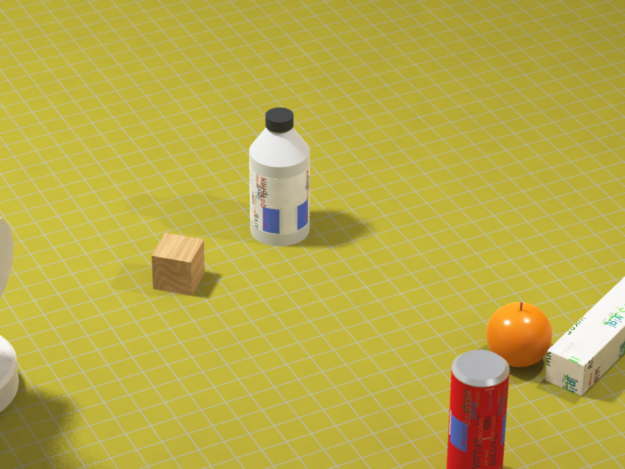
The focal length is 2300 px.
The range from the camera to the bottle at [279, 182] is 2.44 metres.
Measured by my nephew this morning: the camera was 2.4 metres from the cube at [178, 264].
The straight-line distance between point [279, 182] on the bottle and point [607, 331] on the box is 0.39 metres.
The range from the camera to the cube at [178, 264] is 2.4 metres.
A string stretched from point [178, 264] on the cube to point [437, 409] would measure 0.33 metres.
